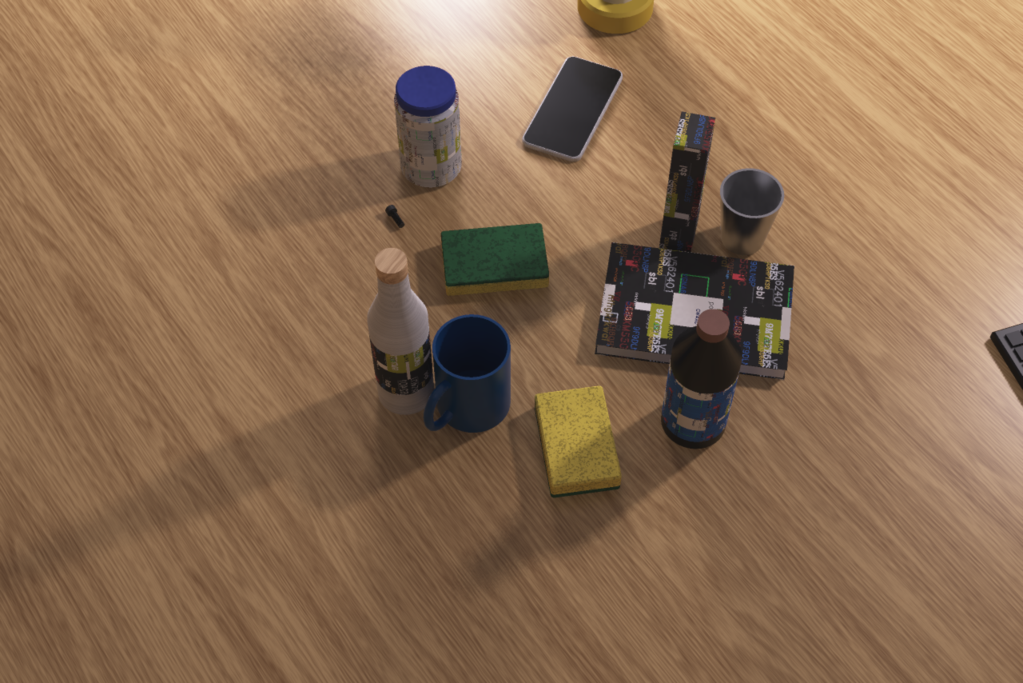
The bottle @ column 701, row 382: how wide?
0.07 meters
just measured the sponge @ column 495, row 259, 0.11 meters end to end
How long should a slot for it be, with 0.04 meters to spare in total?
0.15 meters
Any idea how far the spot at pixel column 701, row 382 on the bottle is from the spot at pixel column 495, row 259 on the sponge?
0.31 meters
